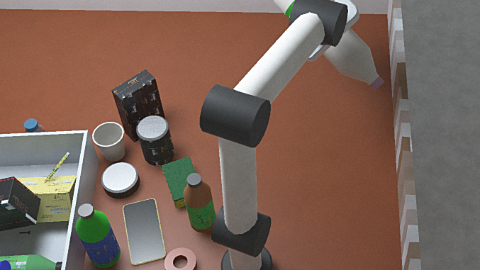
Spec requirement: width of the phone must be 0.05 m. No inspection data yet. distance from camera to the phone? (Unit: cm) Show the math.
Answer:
Physical size ≈ 7.6 cm
Endpoints: (127, 235), (161, 228)
Size in the image = √((161 - 127)² + (235 - 228)²) = 35 px
Focal length ≈ 750 px
Distance = focal length × physical size / size in the image = 750 × 7.6 / 35 = 162.9 cm
